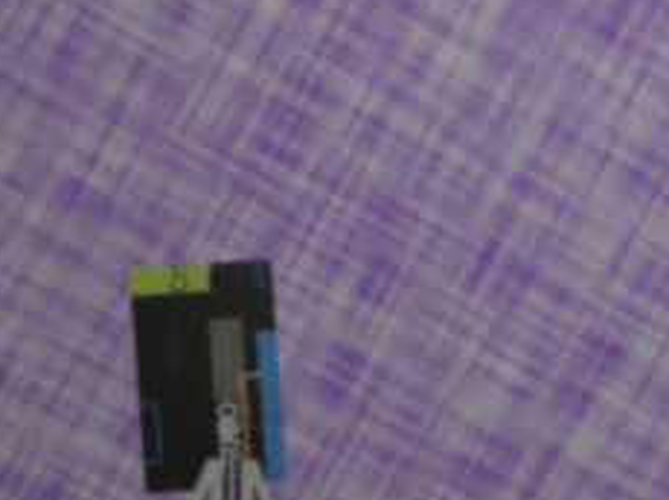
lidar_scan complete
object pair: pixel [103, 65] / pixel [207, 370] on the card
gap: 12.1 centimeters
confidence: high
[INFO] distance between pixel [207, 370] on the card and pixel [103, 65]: 12.1 centimeters.
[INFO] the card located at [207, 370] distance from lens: 32.8 centimeters.
